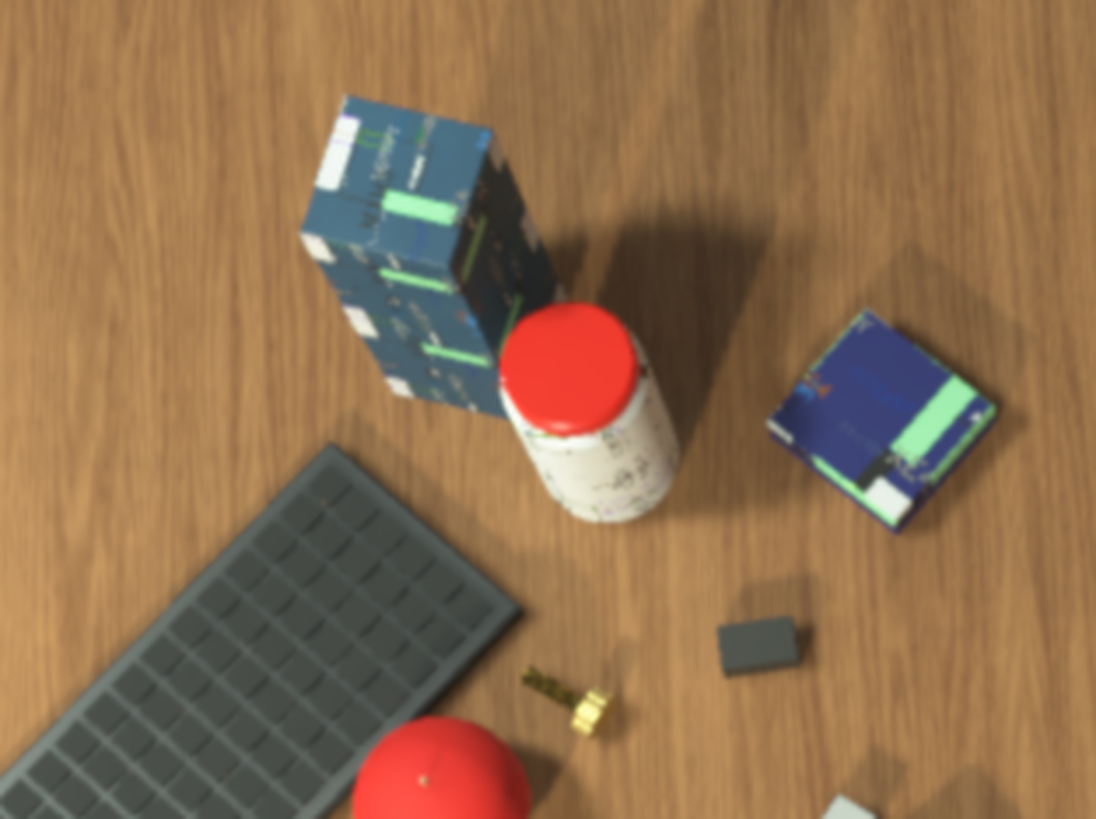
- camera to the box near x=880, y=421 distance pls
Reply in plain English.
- Somewhere near 5.8 feet.
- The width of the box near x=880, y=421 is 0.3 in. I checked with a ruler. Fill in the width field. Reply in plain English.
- That 0.3 in doesn't fit this picture. I'd estimate 0.3 feet.
